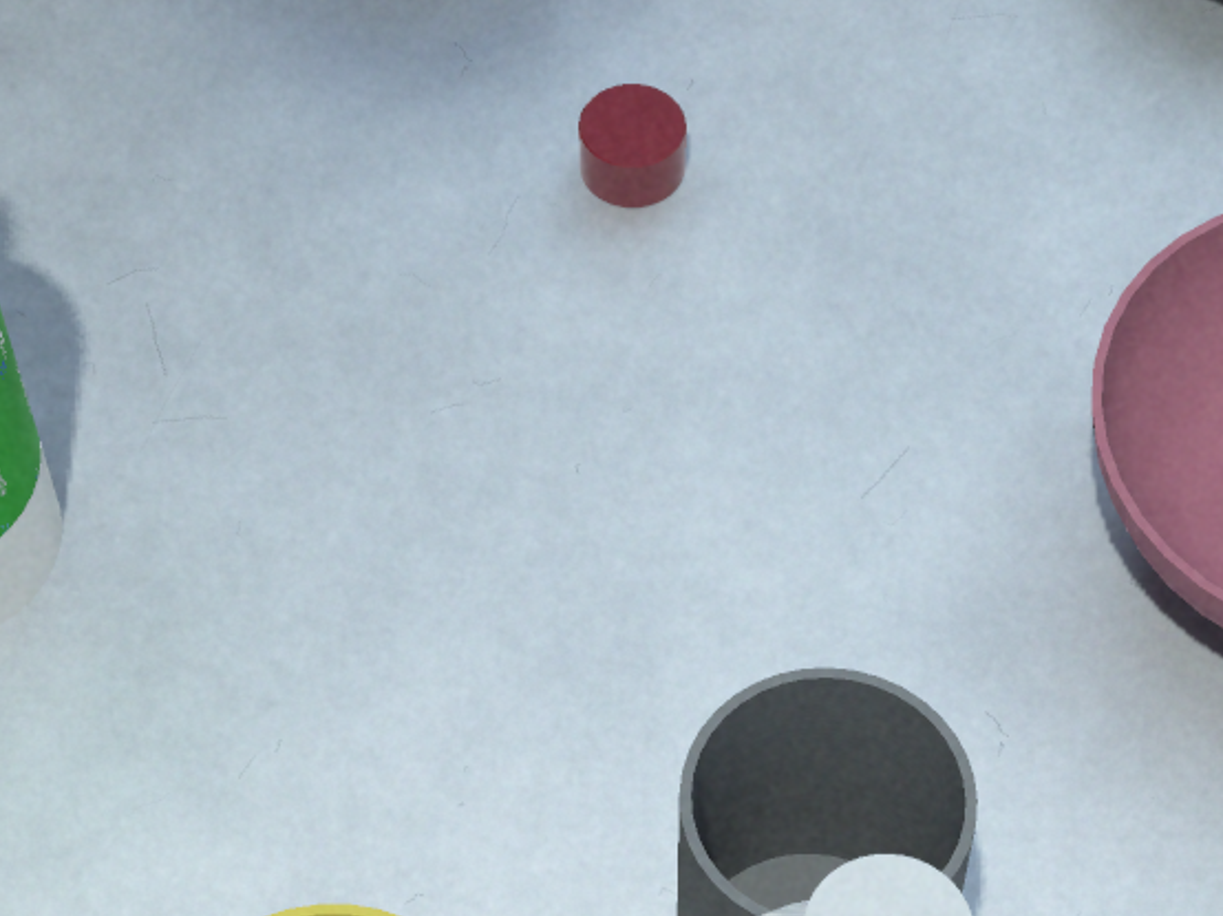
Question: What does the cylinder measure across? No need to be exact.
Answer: About 3 cm.

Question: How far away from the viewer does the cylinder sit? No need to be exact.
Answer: About 101 cm.

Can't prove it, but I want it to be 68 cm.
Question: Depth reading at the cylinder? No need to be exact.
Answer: About 101 cm.

